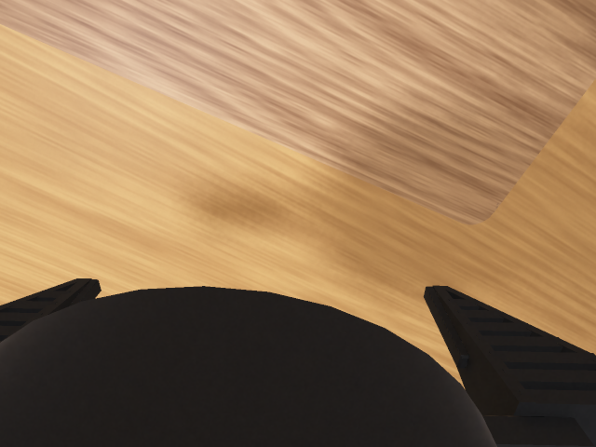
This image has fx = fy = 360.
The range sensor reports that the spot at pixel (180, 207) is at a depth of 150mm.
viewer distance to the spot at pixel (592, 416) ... 56mm
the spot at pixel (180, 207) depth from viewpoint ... 150mm
